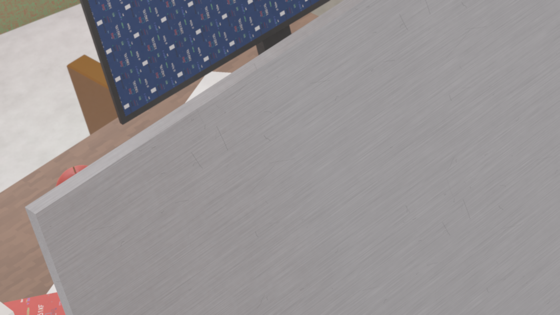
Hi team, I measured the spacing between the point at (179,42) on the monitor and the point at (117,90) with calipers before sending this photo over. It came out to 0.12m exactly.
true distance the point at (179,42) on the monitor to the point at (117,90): 0.12m
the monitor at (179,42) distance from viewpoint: 2.67m
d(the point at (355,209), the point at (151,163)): 0.31m
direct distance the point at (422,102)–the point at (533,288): 0.38m
